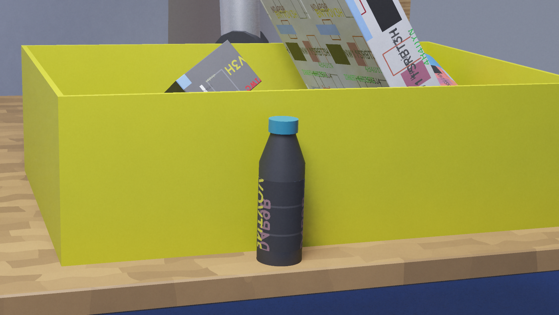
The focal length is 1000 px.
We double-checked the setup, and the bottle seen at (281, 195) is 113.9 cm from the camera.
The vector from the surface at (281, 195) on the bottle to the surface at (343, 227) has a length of 13.7 cm.
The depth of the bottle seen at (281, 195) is 113.9 cm.
